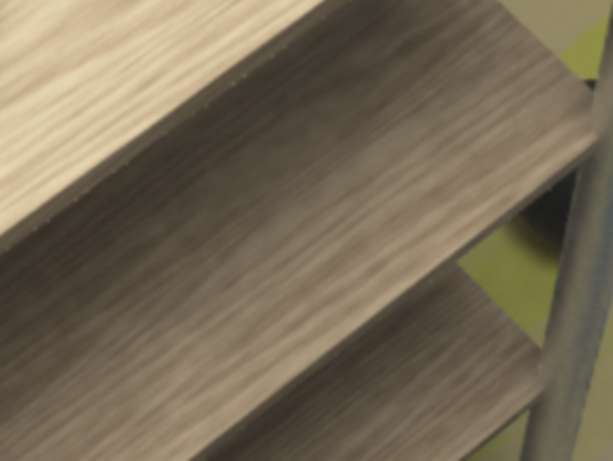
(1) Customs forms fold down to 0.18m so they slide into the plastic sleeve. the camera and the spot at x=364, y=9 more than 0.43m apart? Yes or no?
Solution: Yes.
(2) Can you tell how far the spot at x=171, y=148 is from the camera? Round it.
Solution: 0.6m.
